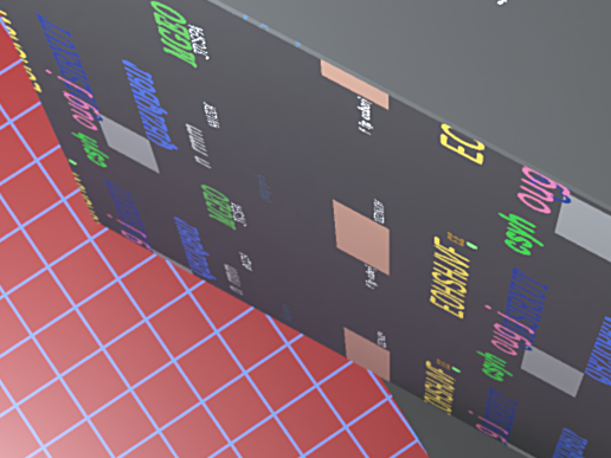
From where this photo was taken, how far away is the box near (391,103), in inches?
19.4 inches.
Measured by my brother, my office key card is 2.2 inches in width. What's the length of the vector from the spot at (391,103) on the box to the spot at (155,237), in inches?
11 inches.
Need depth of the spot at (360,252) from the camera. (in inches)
24.8 inches.
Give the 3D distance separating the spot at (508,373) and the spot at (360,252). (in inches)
2.7 inches.
